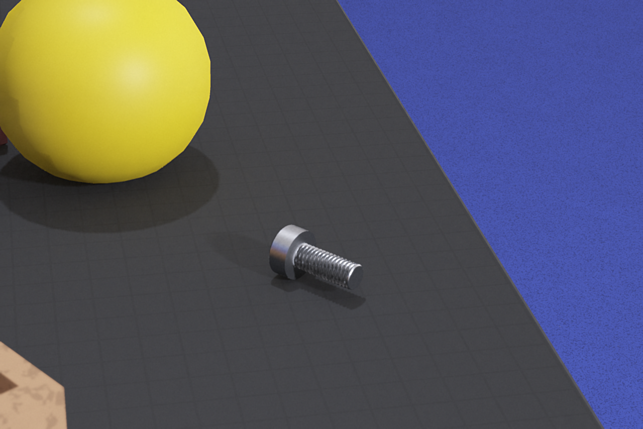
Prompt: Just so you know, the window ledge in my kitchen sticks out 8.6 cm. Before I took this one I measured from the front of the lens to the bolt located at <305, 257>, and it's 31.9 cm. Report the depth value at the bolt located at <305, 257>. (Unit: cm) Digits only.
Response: 31.9

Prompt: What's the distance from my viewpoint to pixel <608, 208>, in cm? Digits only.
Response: 180

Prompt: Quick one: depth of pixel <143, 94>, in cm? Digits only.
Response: 33.6

